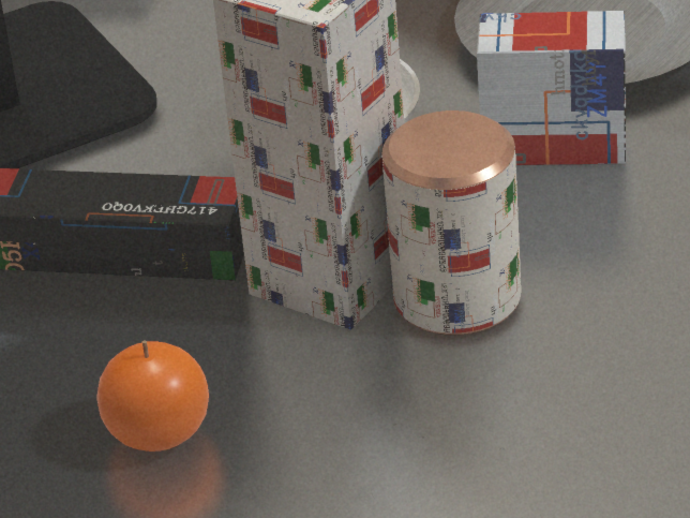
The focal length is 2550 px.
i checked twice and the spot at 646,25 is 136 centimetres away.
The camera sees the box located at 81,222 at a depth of 121 centimetres.
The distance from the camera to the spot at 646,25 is 136 centimetres.
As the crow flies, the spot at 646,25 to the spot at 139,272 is 32 centimetres.
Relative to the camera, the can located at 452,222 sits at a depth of 112 centimetres.
